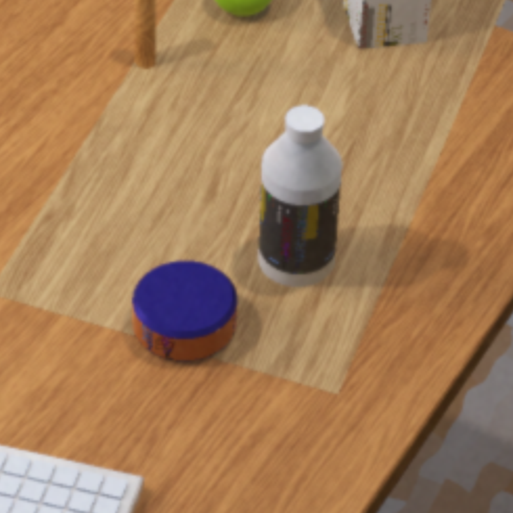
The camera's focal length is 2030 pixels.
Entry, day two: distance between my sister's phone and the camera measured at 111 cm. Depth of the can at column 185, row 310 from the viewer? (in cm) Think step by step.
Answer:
True size ≈ 8.2 cm
Edge pixels: (132, 310), (235, 310)
Apparent size = 235 - 132 = 103 px
Depth = focal length * true size / apparent size = 2030 * 8.2 / 103 = 161.6 cm
